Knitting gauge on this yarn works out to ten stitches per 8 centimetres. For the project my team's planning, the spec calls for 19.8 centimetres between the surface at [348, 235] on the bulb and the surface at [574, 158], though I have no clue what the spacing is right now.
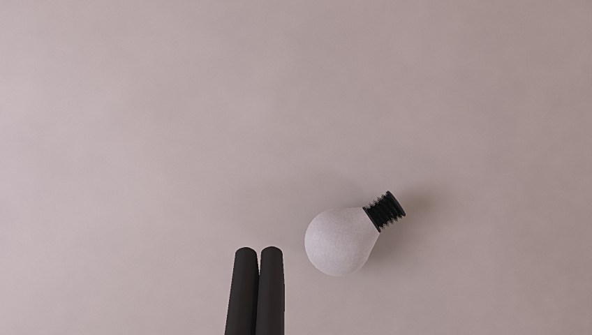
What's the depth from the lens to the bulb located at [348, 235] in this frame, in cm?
~19.9 centimetres.

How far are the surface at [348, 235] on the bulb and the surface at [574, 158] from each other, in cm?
~13.9 centimetres.

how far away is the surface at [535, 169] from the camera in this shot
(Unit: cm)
~22.6 centimetres.

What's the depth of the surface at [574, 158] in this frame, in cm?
~22.4 centimetres.

